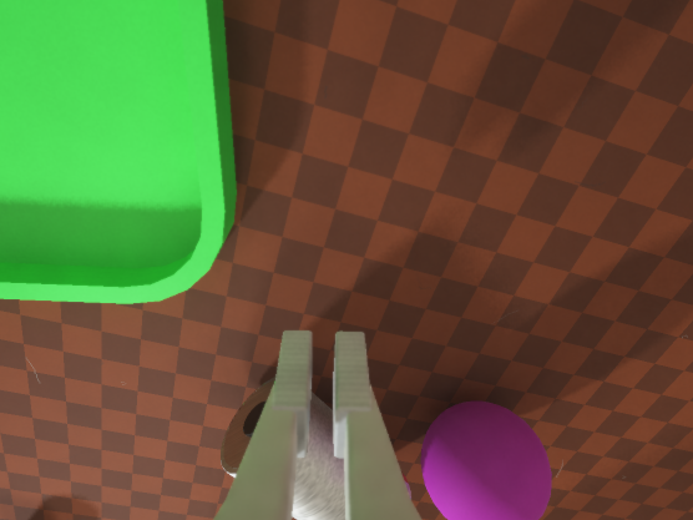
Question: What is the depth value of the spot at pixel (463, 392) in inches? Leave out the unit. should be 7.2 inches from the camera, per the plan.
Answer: 5.6

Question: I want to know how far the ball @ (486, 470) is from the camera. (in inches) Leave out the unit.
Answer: 4.4

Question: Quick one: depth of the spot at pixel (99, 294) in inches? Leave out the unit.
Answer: 4.1

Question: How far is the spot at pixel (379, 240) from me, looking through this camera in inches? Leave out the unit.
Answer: 4.4

